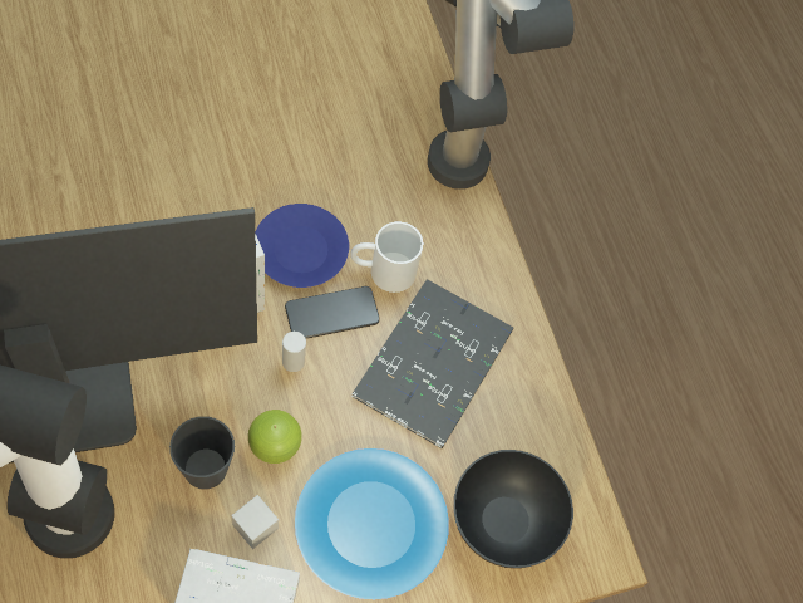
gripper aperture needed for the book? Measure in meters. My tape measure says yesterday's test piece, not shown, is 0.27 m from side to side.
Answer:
about 0.16 m
